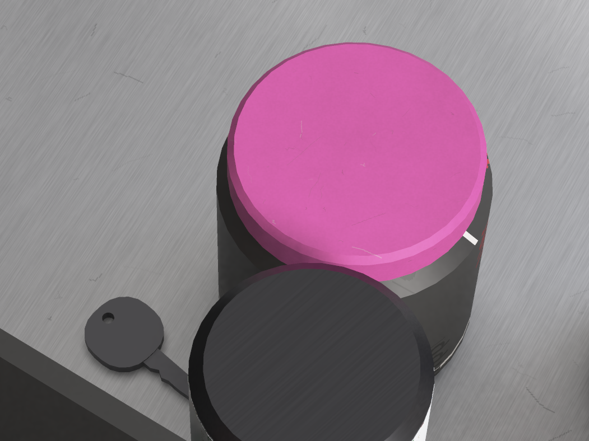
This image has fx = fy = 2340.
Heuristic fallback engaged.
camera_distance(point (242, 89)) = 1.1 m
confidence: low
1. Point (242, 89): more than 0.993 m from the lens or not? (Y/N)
N
